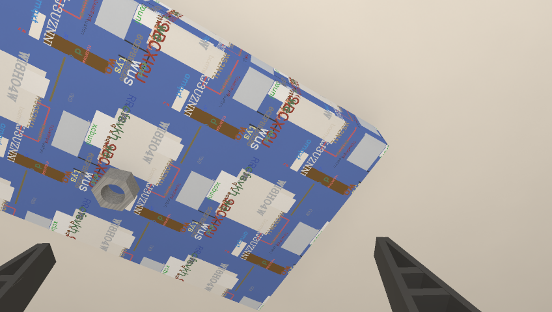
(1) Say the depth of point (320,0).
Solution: 19.1 cm
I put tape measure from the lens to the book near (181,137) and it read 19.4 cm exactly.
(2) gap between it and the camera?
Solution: 19.4 cm
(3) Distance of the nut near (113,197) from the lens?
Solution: 20.4 cm
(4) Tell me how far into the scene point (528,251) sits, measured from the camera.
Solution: 27.1 cm
